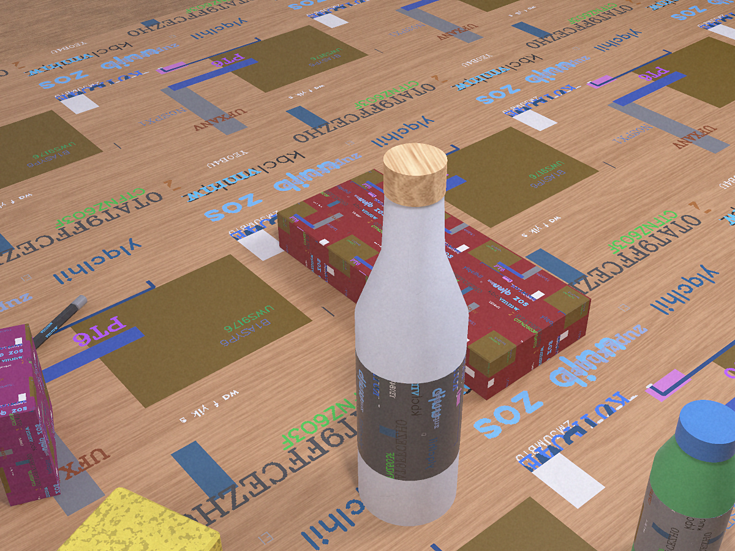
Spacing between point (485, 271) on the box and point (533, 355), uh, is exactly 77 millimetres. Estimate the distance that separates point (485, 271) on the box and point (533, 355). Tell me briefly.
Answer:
Straight line: 77 millimetres.
